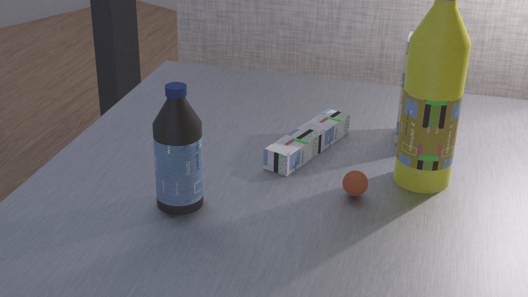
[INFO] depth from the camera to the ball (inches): 41.4
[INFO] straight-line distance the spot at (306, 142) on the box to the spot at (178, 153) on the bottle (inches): 10.4
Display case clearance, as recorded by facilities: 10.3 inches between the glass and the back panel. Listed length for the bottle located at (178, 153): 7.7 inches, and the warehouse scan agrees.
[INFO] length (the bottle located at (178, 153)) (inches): 7.7
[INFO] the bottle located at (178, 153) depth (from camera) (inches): 38.5
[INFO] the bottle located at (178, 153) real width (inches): 2.7
